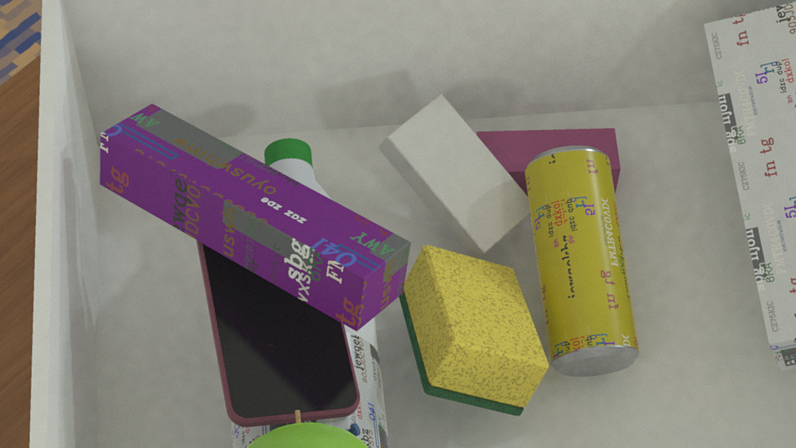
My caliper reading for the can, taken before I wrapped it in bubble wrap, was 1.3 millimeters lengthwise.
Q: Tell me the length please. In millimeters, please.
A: That 1.3 millimeters doesn't fit this picture. I'd estimate 140 millimeters.
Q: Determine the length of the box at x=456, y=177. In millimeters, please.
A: 94 millimeters
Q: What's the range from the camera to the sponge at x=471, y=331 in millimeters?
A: 910 millimeters
